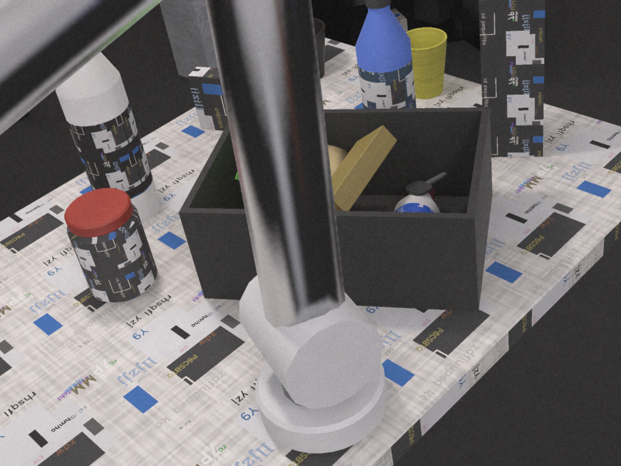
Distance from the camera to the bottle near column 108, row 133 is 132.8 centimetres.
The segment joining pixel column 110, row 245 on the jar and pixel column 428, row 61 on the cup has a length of 67.2 centimetres.
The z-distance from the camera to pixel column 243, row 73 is 76 centimetres.
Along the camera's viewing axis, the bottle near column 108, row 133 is 132.8 centimetres out.
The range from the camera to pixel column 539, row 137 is 139.1 centimetres.
